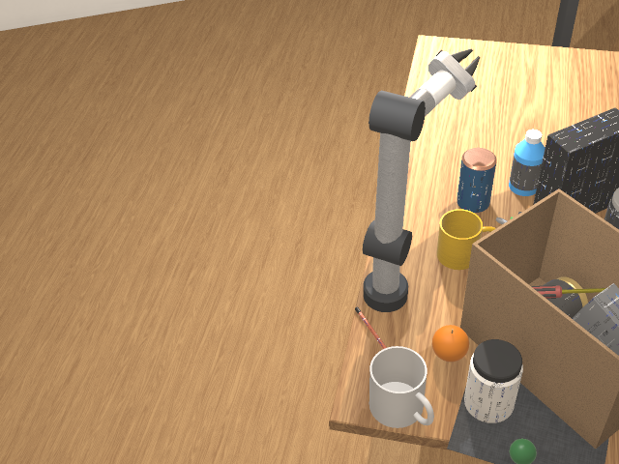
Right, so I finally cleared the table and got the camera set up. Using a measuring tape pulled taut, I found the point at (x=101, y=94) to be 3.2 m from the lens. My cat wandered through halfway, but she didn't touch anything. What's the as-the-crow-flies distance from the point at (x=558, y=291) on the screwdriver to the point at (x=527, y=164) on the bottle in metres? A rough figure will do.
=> 0.3 m.
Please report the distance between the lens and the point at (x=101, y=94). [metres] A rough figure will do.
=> 3.2 m.
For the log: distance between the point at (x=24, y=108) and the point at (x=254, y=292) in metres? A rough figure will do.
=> 1.3 m.
